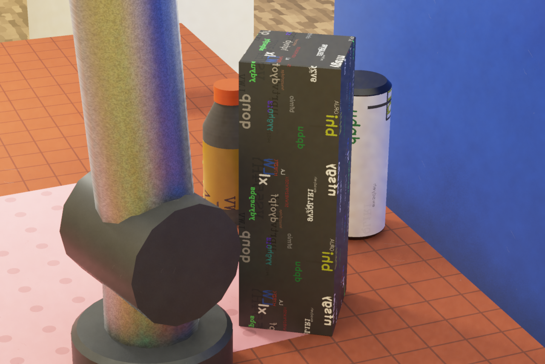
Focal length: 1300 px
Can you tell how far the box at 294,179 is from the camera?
0.89 meters.

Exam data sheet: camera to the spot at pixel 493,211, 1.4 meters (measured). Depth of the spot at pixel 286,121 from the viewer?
It's 0.88 meters away.

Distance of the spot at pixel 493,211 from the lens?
The stated value is 1.4 meters.

